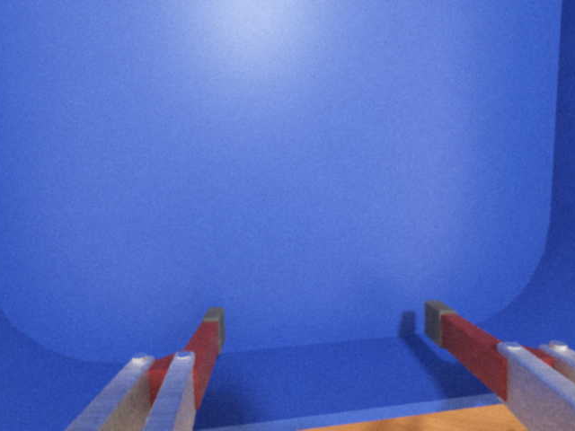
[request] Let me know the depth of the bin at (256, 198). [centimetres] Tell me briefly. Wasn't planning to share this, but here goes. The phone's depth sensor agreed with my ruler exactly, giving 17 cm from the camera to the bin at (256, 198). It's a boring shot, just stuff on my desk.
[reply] The depth of the bin at (256, 198) is 17 cm.
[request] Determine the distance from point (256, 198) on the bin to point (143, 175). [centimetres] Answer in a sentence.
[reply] The 3D distance between point (256, 198) on the bin and point (143, 175) comes to 5.5 cm.
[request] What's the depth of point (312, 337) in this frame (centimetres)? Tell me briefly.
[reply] The scene depth at point (312, 337) is 18.3 cm.
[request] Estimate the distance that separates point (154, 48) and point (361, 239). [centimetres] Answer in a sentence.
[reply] A string stretched from point (154, 48) to point (361, 239) would measure 13.8 cm.
